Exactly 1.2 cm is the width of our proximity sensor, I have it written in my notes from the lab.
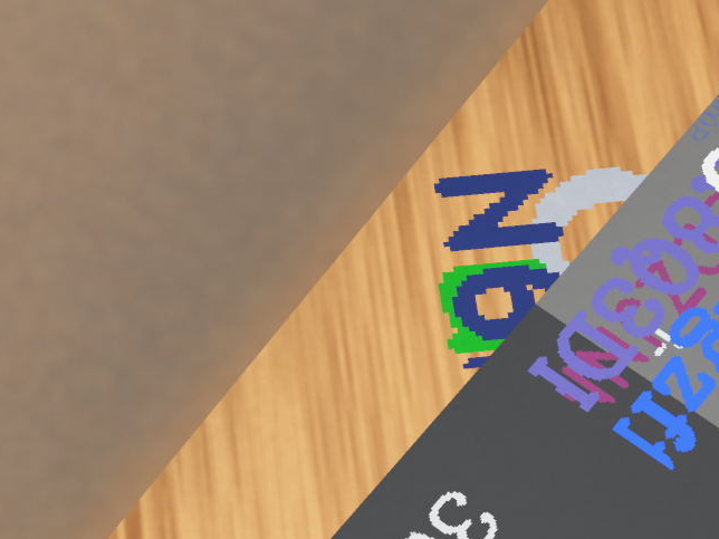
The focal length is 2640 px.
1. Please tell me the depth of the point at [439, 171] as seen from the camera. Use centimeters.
36.3 cm
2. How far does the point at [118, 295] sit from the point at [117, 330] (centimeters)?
0.7 cm
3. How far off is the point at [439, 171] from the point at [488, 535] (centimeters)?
6.4 cm
